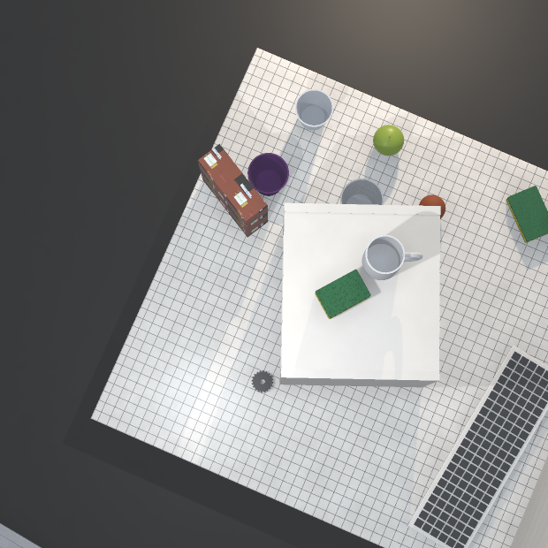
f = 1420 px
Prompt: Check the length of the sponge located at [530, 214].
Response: 10 centimetres

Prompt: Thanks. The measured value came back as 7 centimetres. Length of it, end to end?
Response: 7 centimetres

